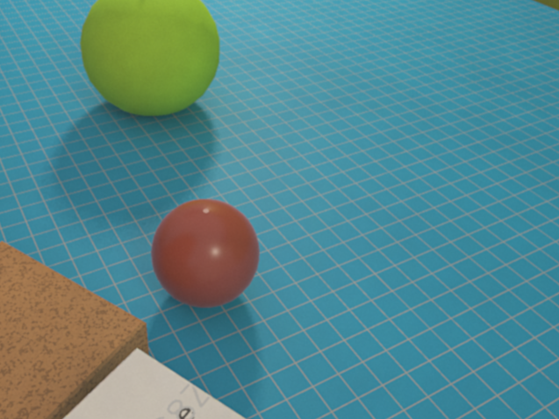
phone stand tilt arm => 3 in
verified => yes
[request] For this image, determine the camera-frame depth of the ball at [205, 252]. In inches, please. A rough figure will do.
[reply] Approx. 8 in
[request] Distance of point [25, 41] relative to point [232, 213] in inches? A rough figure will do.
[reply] Approx. 10 in
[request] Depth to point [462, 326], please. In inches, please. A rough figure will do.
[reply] Approx. 9 in
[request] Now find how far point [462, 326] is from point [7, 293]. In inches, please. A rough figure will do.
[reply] Approx. 6 in
